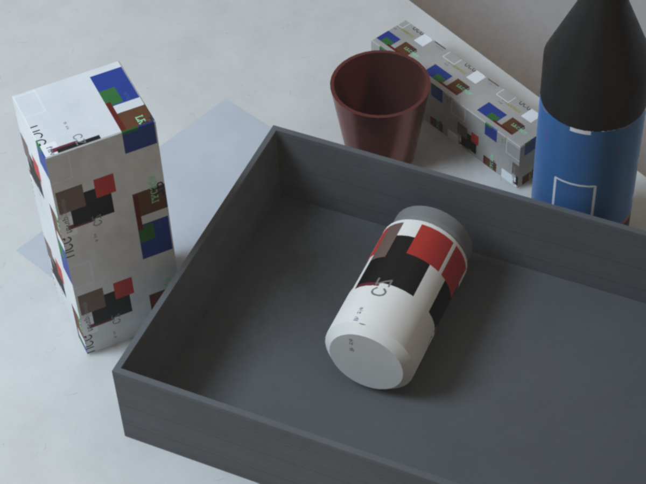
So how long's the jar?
approximately 14.2 centimeters
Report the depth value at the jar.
approximately 118.7 centimeters
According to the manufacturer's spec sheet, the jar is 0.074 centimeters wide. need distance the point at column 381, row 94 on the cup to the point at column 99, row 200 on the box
approximately 31.8 centimeters
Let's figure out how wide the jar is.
Roughly 6.7 centimeters. The 0.074 centimeters figure must have the wrong number or unit.
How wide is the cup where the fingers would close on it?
approximately 7.5 centimeters
